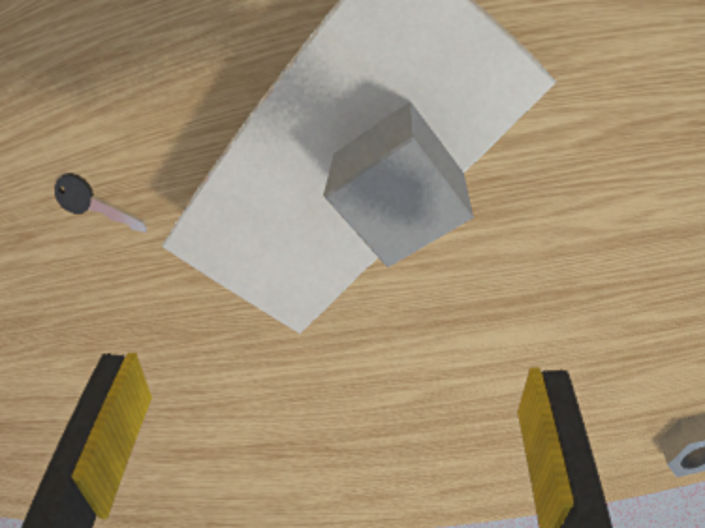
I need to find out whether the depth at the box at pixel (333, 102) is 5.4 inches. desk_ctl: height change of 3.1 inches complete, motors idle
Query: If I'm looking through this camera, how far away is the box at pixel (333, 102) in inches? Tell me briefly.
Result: Looks like 6.8 inches.
